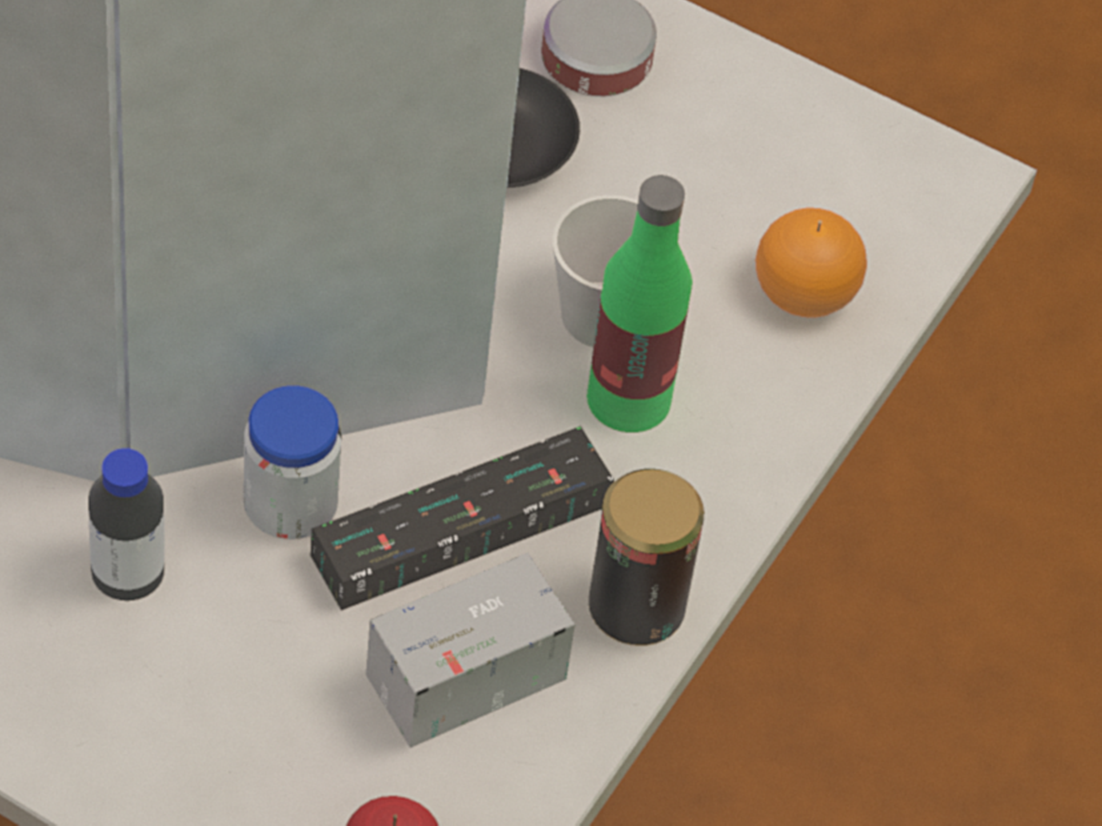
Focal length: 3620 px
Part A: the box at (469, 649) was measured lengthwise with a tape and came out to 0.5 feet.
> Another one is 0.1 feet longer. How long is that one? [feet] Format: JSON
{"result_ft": 0.6}
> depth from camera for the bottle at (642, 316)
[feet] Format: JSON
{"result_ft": 9}
